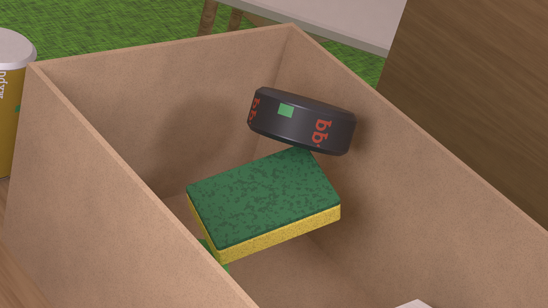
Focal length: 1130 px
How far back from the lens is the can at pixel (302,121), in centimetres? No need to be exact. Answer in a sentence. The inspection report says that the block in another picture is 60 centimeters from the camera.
The camera is 86 centimeters from the can at pixel (302,121).
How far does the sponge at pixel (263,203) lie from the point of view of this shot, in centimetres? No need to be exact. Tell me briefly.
Close to 87 centimeters.
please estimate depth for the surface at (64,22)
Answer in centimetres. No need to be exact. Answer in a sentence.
Its depth is about 287 centimeters.
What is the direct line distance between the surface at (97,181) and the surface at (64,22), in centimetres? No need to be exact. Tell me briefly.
roughly 216 centimeters
